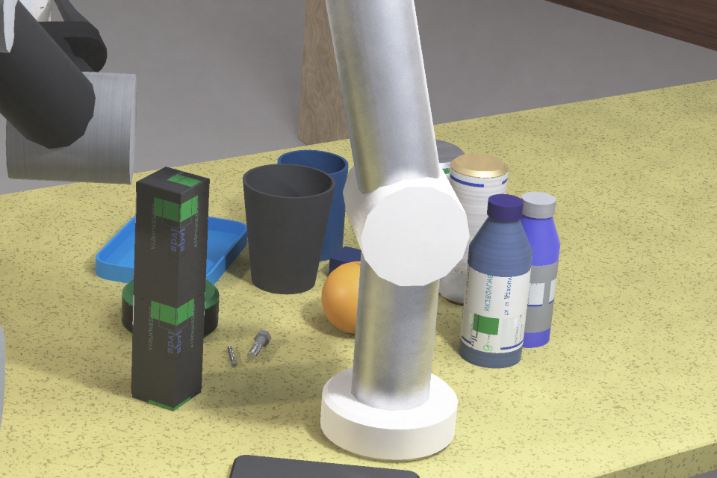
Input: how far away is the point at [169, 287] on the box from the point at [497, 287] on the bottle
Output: Between the point at [497, 287] on the bottle and the point at [169, 287] on the box, the distance is 1 foot.
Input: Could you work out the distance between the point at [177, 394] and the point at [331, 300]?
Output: As the crow flies, the point at [177, 394] to the point at [331, 300] is 0.6 feet.
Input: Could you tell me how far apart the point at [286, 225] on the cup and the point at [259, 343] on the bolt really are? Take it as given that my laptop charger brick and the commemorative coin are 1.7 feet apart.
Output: In the real scene, the point at [286, 225] on the cup and the point at [259, 343] on the bolt are separated by 0.4 feet, point to point.
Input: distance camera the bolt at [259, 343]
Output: Measured from the camera, the bolt at [259, 343] is 5.7 feet away.
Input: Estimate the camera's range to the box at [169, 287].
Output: The depth of the box at [169, 287] is 5.2 feet.
